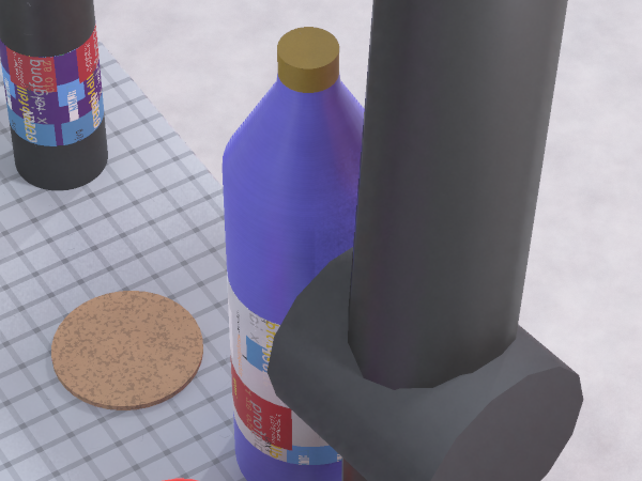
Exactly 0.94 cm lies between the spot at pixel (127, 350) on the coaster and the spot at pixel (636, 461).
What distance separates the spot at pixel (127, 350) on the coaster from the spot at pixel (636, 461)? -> 0.94 cm can't be right. It looks like about 0.94 m.
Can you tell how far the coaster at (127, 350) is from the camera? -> About 1.417 m.
